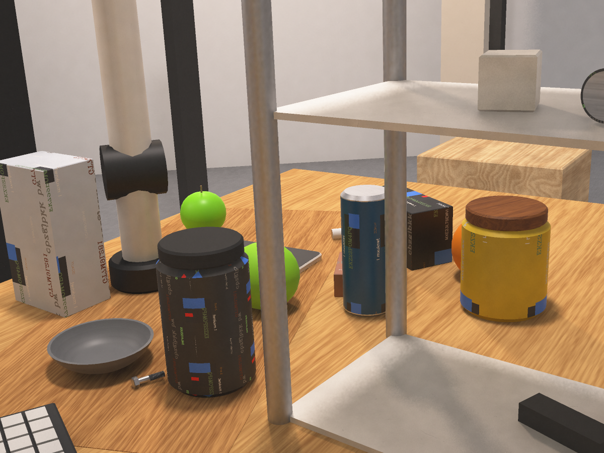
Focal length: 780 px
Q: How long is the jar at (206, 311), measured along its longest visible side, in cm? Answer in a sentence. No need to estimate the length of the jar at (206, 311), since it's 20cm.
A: Along its longest axis, the jar at (206, 311) measures 20cm.
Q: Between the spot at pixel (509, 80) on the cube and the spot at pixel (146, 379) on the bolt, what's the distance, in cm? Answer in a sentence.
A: The segment joining the spot at pixel (509, 80) on the cube and the spot at pixel (146, 379) on the bolt has a length of 55.4cm.
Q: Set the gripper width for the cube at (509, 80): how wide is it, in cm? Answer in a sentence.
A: Measured across, the cube at (509, 80) comes to 5.4cm.
